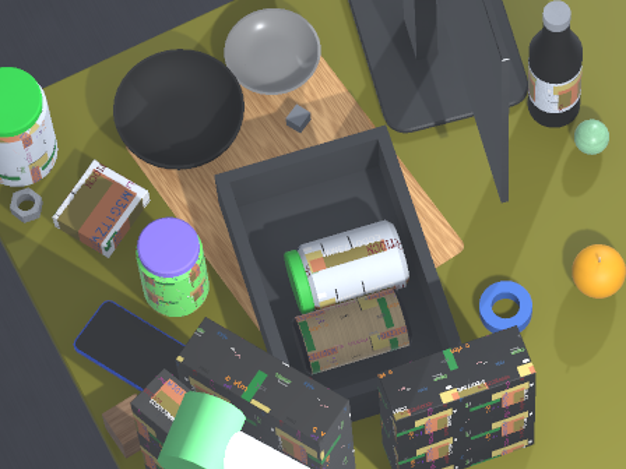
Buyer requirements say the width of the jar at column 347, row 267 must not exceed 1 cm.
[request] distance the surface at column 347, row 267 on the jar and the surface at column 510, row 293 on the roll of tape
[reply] About 19 cm
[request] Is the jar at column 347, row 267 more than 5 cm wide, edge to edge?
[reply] Yes
